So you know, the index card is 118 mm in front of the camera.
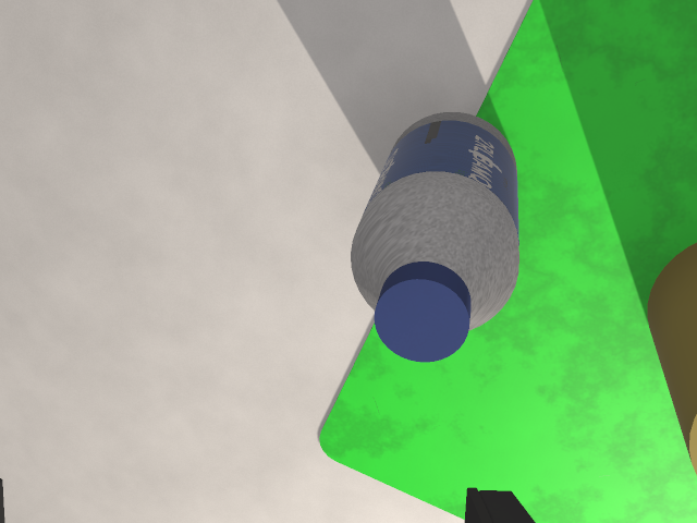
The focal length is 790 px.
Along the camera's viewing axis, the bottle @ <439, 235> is 265 mm out.
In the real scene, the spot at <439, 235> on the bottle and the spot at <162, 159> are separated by 192 mm, point to point.
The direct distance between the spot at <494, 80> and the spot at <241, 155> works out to 128 mm.
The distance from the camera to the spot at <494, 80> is 355 mm.
